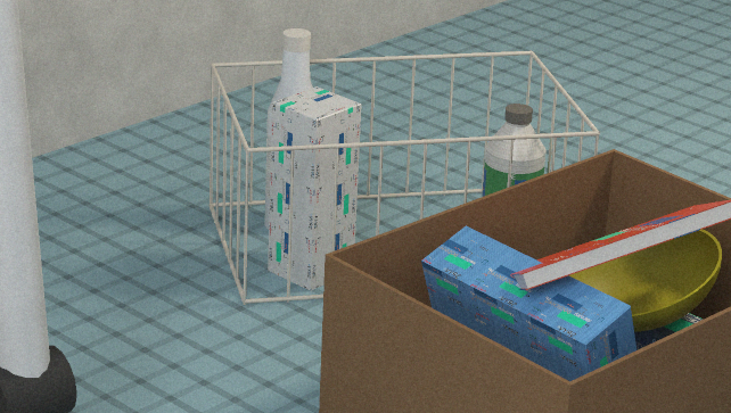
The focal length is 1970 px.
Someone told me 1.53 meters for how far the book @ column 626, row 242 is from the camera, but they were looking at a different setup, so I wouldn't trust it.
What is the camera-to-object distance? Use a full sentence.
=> The book @ column 626, row 242 sits 1.77 meters from the camera.
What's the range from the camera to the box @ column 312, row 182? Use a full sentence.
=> The scene depth at the box @ column 312, row 182 is 2.04 meters.
